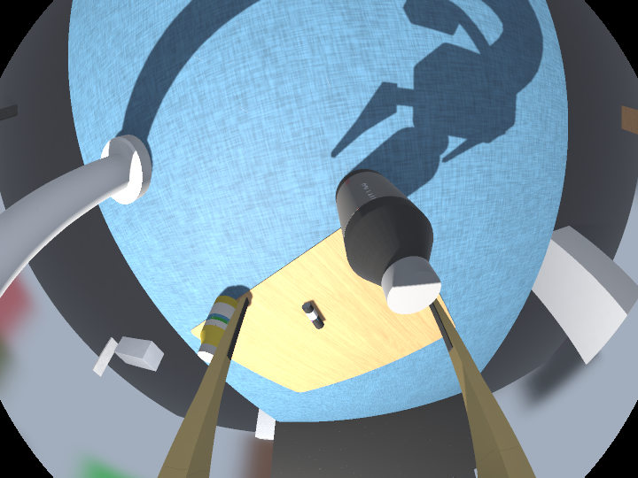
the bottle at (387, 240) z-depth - 119 millimetres
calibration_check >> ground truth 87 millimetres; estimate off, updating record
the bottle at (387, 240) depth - 87 millimetres
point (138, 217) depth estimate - 179 millimetres
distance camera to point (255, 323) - 248 millimetres
